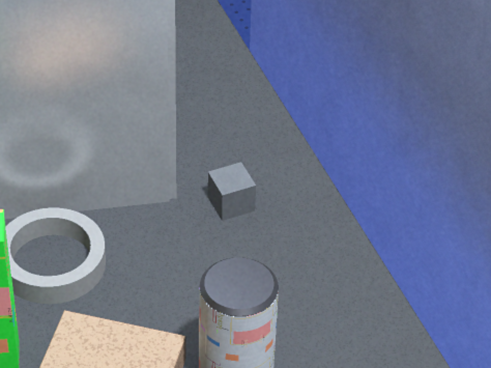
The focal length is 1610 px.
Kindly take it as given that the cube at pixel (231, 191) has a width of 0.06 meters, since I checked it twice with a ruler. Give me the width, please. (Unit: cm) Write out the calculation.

Actual size ≈ 6.0 cm (given)
No estimate is needed, so the answer is 6.0 cm.
